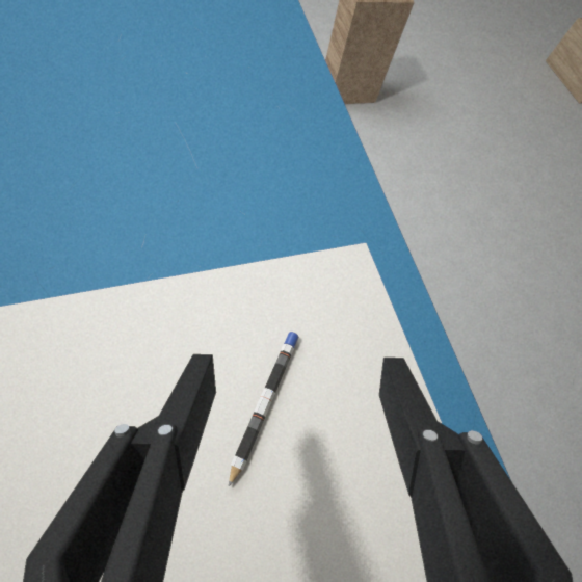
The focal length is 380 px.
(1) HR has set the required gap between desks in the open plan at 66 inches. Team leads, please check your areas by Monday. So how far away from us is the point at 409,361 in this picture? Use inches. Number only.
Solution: 13.2
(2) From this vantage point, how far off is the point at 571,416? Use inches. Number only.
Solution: 43
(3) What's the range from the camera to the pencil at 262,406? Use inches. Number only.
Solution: 11.4
